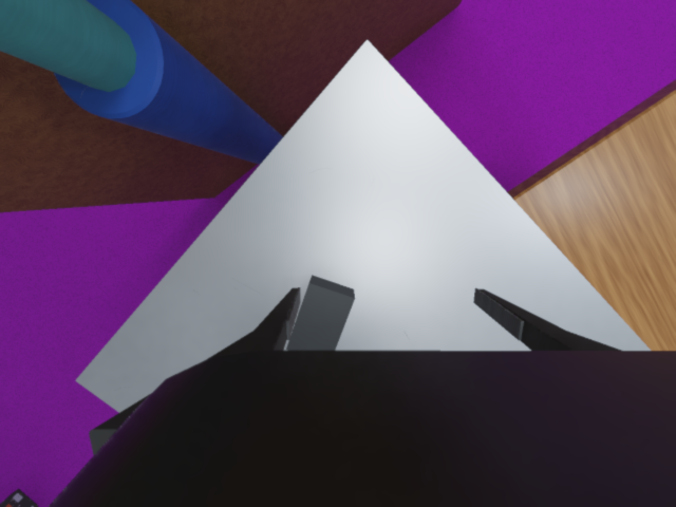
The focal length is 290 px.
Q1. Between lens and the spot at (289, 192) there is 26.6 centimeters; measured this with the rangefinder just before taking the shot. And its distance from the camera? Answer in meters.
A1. 0.266 metres

